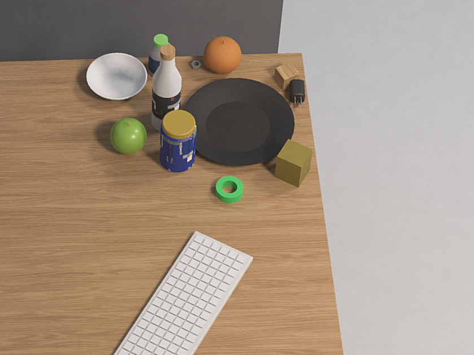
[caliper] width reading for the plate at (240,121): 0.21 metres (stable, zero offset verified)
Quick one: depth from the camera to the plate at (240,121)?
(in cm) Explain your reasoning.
Physical size ≈ 21.0 cm, as given
Edges: (196, 135), (289, 105)
Size in pixels = √((289 − 196)² + (135 − 105)²) = 98 px
Focal length ≈ 1730 px
Distance from the camera = focal length × physical size ÷ size in pixels = 1730 × 21.0 ÷ 98 = 370.7 cm
